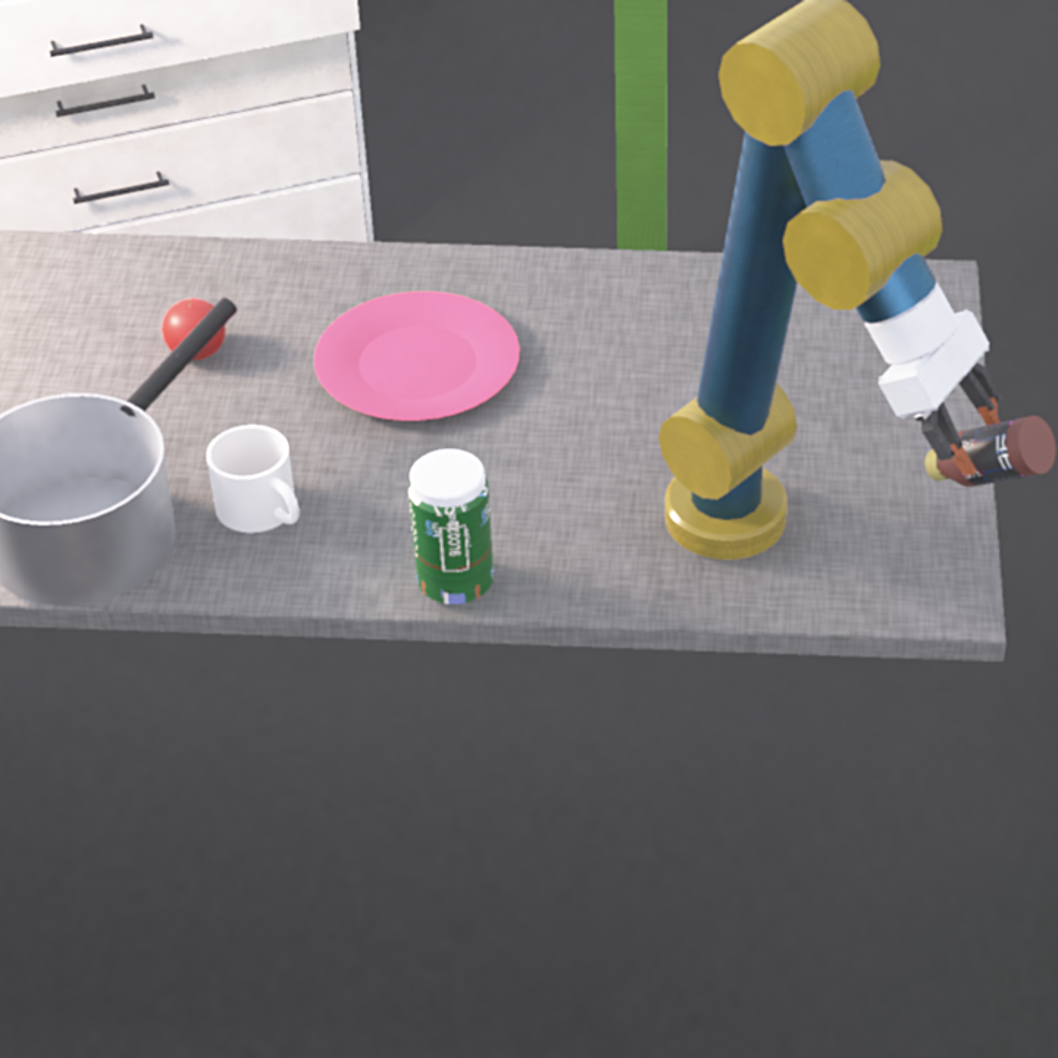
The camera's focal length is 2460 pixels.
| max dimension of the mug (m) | 0.11 |
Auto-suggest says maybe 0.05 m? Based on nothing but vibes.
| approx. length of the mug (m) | 0.11 |
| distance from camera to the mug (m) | 2.52 |
